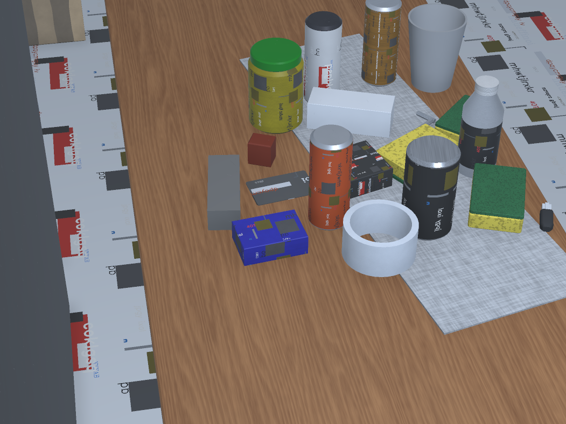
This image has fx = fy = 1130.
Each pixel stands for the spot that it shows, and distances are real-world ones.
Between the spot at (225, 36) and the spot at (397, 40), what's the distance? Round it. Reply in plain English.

That's roughly 1 foot.

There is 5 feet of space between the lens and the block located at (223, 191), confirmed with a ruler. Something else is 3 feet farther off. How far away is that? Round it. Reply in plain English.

Going by the figure you gave, it's 8 feet.

